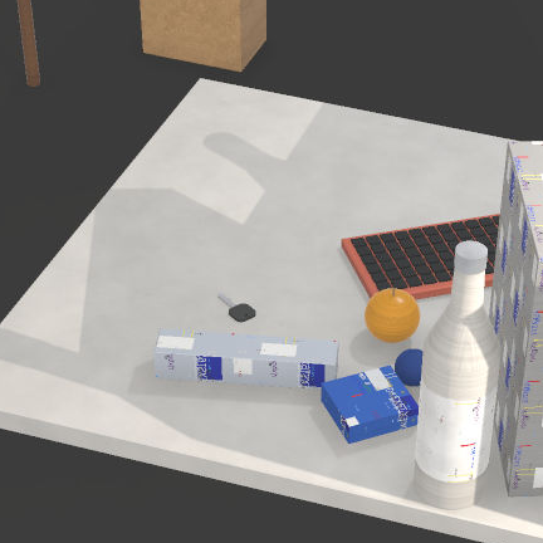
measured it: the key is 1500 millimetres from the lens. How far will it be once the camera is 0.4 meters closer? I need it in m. 1.1 meters.
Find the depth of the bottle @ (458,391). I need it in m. 1.23 meters.
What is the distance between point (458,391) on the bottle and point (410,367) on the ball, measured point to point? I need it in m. 0.19 meters.
